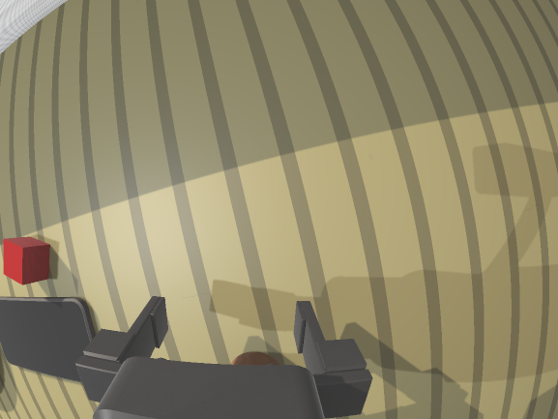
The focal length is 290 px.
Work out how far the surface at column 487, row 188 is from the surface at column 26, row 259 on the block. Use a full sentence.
The segment joining the surface at column 26, row 259 on the block and the surface at column 487, row 188 has a length of 32.5 cm.
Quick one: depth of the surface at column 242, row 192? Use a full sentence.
The camera is separated from the surface at column 242, row 192 by 16.9 cm.
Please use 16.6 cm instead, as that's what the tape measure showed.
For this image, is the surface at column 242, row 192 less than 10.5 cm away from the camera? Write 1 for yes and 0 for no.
0
